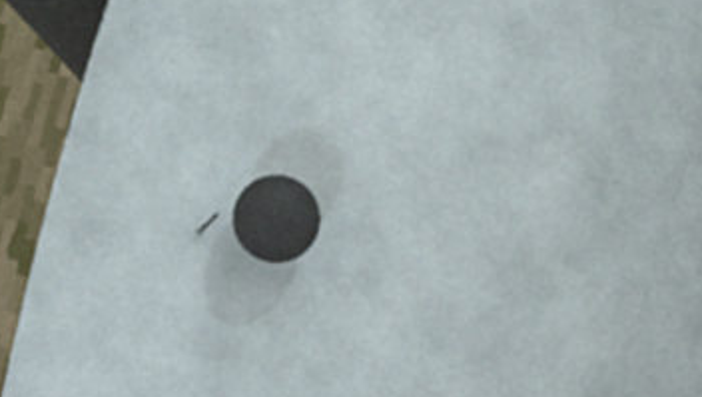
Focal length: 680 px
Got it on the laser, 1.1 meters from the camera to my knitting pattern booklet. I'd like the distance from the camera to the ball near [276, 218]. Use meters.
0.406 meters
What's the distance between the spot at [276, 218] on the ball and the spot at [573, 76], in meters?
0.266 meters
